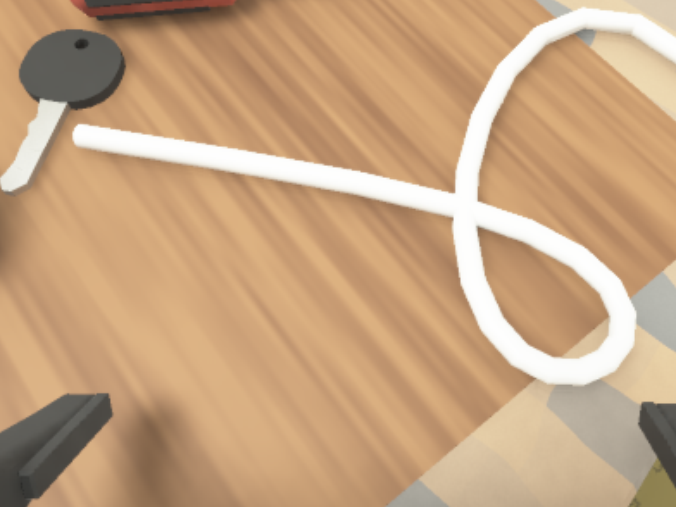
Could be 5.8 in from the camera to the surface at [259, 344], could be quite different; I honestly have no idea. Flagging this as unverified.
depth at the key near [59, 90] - 7 in.
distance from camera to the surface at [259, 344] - 5.7 in.
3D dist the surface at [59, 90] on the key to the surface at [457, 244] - 4.7 in.
